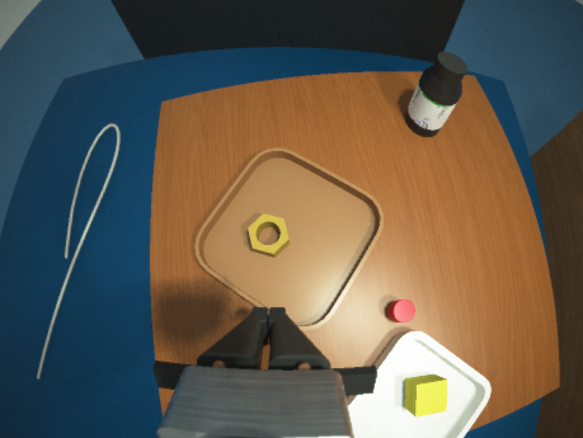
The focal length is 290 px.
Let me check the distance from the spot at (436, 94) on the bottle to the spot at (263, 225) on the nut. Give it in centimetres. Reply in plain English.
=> It's about 20.3 cm.
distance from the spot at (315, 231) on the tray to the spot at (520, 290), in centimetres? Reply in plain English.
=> approx 23 cm
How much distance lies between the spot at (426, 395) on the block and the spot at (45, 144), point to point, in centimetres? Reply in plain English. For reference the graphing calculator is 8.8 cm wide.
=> approx 57 cm
